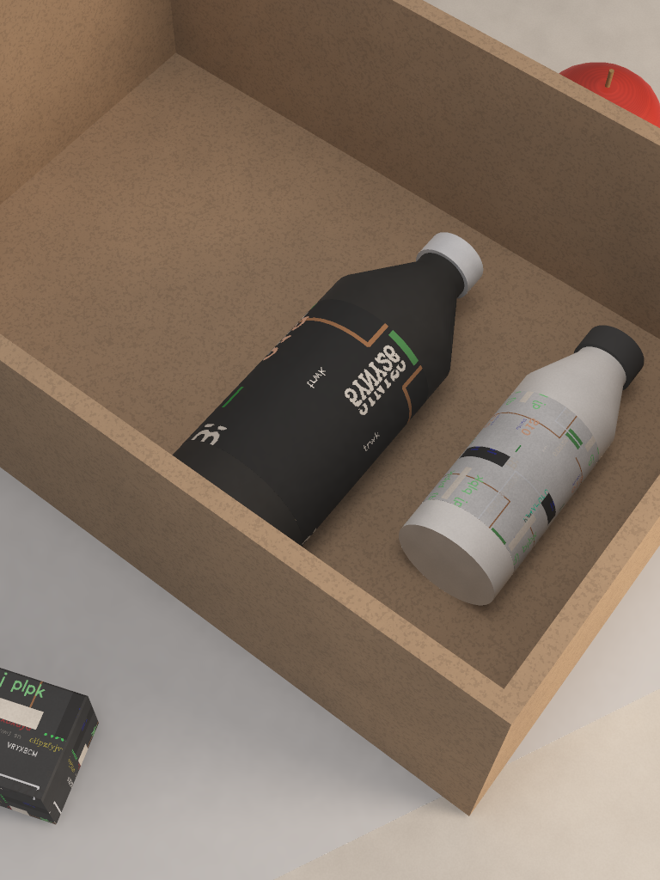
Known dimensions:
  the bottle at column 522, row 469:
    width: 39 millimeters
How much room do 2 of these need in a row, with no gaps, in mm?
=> 78
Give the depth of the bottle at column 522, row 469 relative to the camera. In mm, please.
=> 453
